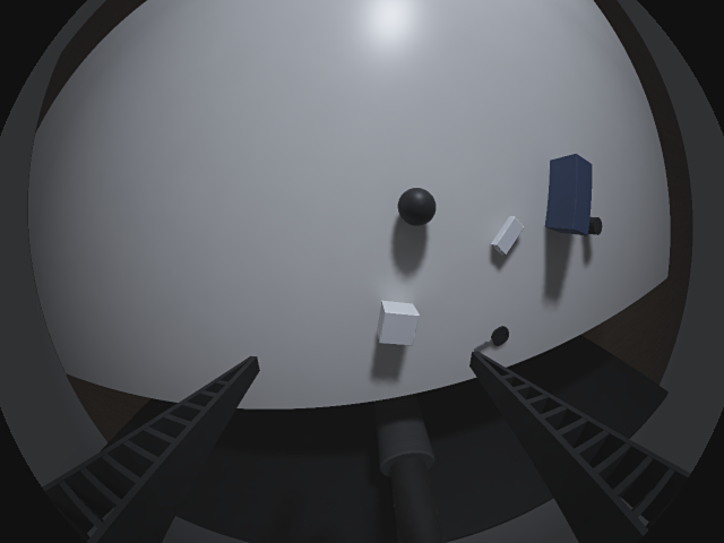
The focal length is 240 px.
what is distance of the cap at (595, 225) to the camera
Roughly 21 centimetres.

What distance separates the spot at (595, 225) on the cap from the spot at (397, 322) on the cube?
I get 30 centimetres.

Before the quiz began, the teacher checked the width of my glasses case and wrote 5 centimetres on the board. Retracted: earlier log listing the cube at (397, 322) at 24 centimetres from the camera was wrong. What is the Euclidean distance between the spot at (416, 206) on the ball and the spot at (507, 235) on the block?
Roughly 12 centimetres.

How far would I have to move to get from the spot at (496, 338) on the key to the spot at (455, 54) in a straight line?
Around 36 centimetres, point to point.

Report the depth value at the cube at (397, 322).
22 centimetres or so.

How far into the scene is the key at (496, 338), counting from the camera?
Somewhere near 26 centimetres.

